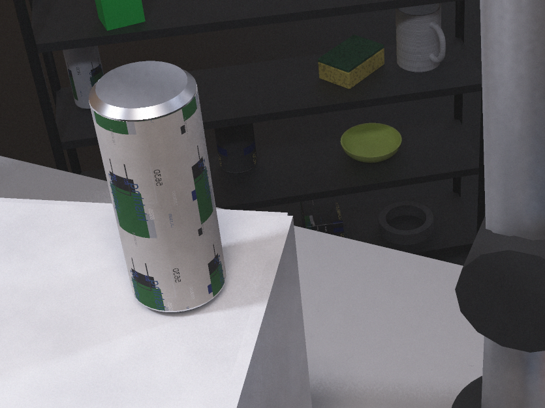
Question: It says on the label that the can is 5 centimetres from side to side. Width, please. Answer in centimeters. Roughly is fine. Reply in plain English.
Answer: You said it's 5 centimetres.

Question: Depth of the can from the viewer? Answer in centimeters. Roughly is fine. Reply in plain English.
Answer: The depth is 54 centimetres.

